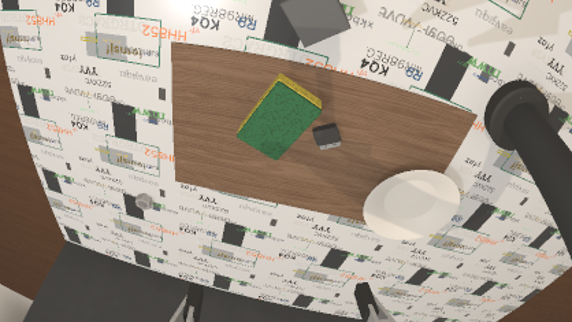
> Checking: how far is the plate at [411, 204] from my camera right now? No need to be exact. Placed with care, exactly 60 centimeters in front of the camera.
60 centimeters.
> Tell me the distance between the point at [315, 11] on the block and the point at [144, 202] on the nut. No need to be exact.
About 53 centimeters.
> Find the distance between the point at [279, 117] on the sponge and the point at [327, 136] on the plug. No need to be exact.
About 9 centimeters.
